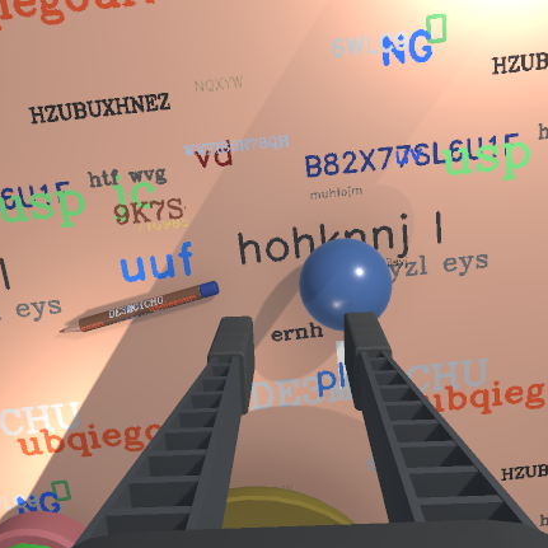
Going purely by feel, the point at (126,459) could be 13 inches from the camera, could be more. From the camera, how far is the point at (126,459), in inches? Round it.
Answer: 15
